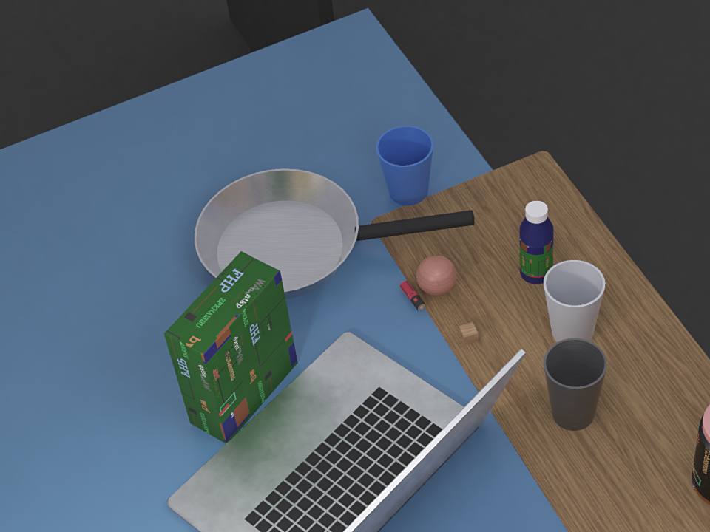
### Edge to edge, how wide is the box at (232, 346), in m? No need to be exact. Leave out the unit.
0.2

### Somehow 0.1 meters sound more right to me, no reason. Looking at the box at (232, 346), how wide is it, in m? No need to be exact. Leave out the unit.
0.2

